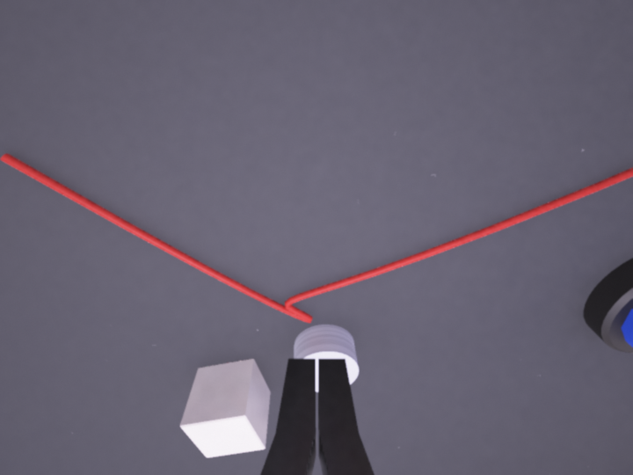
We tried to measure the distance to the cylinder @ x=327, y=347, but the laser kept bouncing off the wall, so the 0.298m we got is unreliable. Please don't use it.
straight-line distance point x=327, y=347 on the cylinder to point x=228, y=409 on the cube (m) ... 0.082
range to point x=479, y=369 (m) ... 0.273
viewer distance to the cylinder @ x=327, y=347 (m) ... 0.219
